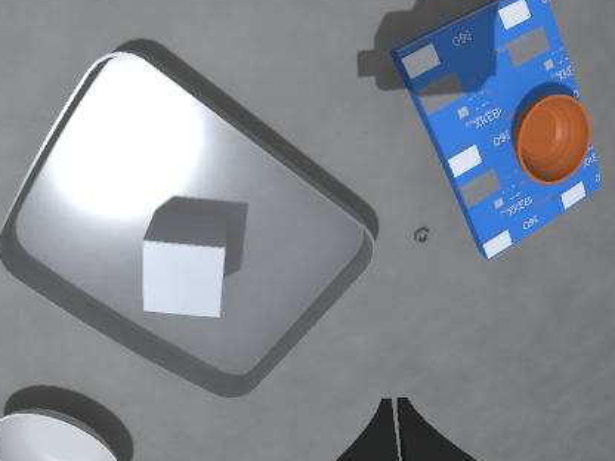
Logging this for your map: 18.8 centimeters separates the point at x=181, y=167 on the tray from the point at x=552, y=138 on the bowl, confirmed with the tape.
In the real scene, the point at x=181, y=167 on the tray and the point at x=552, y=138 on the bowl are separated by 18.8 centimeters, point to point.
